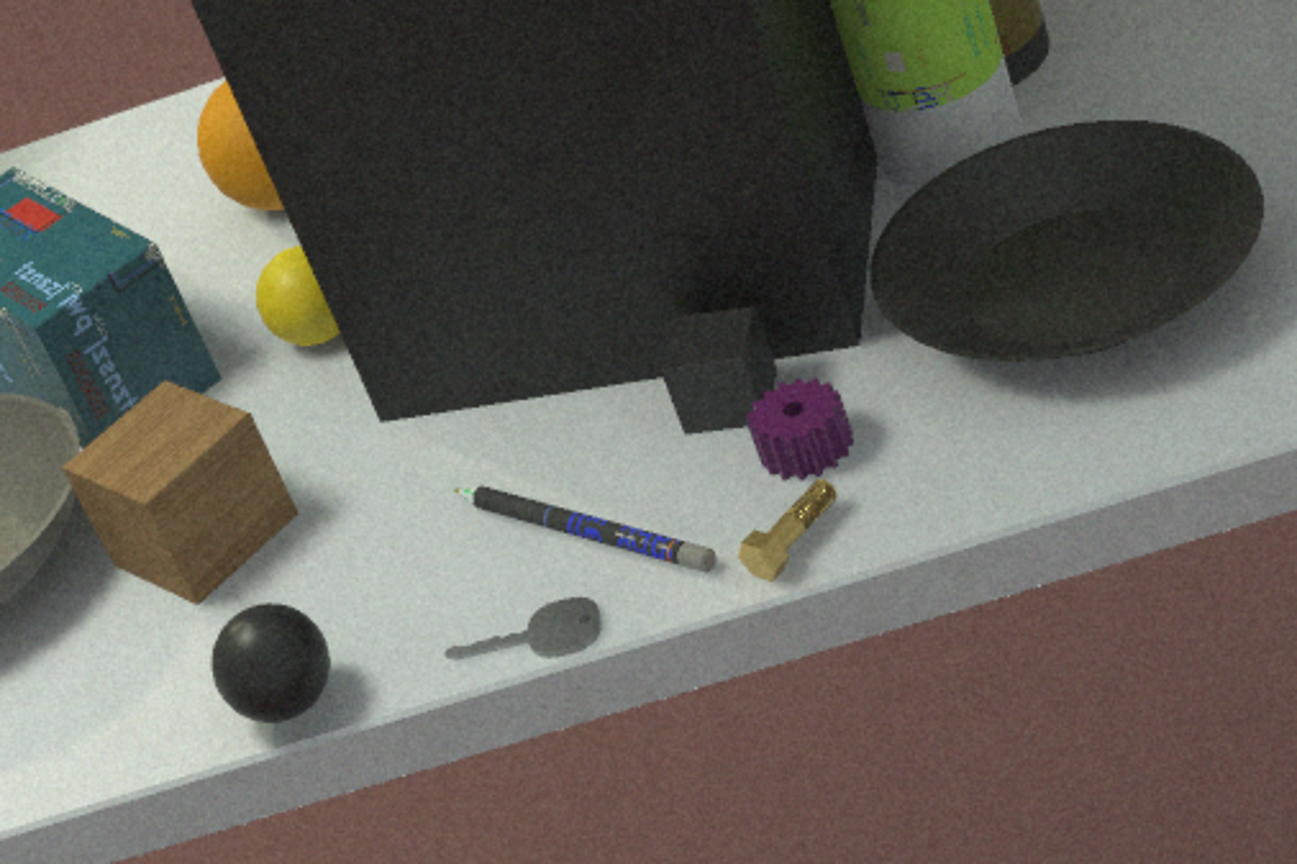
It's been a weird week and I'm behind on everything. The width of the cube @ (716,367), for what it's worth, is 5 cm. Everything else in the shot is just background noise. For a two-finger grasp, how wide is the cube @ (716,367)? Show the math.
Actual span ≈ 5.0 cm (given)
No estimate is needed, so the answer is 5.0 cm.
